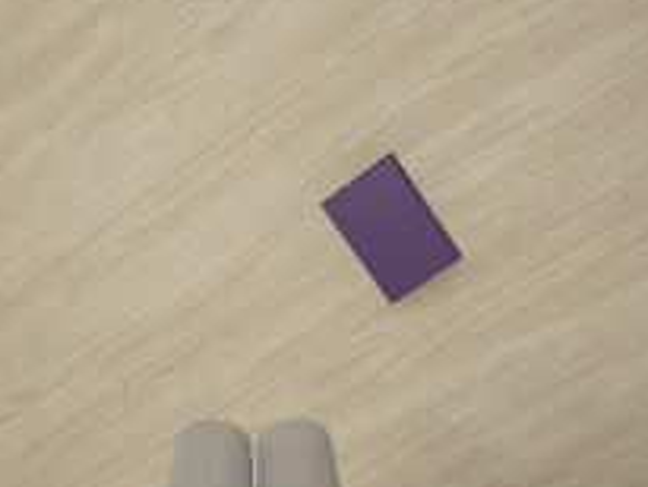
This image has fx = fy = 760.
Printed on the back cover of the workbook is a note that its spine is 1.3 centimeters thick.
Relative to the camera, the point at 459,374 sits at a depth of 38.4 centimeters.
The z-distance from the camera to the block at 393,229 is 35.4 centimeters.
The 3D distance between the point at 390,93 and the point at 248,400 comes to 16.9 centimeters.
